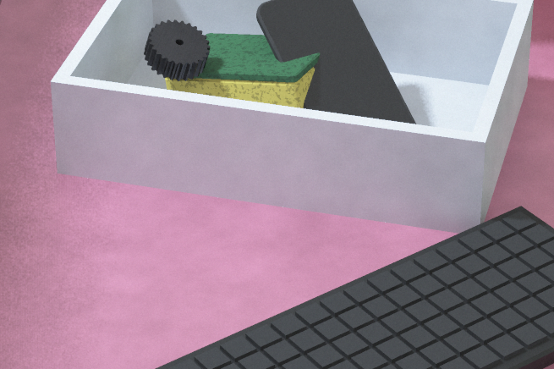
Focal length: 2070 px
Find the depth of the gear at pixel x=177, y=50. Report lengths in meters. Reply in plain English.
The camera is 1.46 m from the gear at pixel x=177, y=50.
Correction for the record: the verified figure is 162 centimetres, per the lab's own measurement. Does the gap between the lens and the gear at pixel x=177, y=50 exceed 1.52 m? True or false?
true
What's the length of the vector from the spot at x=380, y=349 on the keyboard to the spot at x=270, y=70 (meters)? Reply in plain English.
Straight line: 0.3 m.
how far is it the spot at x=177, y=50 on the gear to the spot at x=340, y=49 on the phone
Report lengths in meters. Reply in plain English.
I get 0.13 m.
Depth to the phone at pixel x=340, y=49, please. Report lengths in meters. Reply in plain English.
Depth: 1.64 m.
